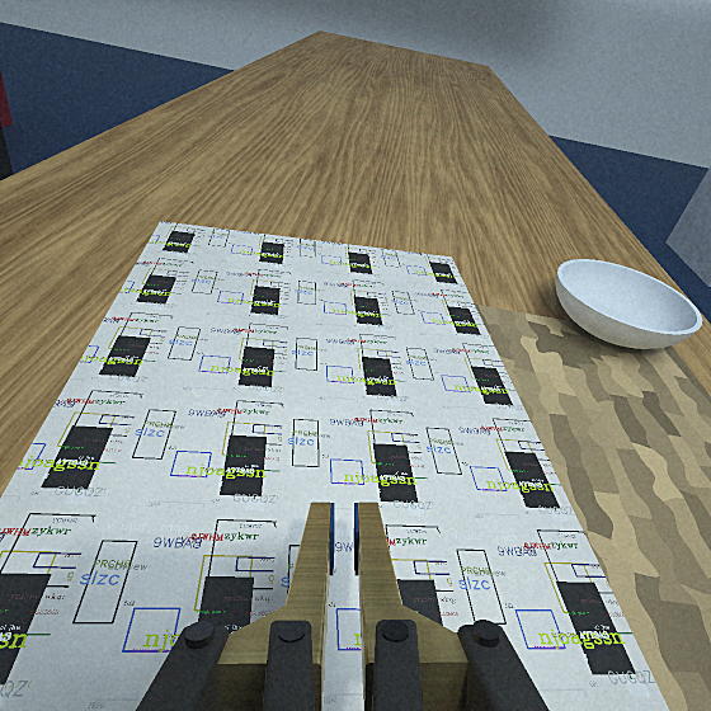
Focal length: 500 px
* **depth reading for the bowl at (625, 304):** 34.5cm.
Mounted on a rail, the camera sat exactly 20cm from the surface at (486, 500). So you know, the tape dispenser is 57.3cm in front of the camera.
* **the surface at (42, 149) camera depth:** 216.7cm.
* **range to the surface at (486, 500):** 20cm.
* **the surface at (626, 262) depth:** 43.1cm.
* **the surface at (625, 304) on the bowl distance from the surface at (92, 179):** 40.4cm.
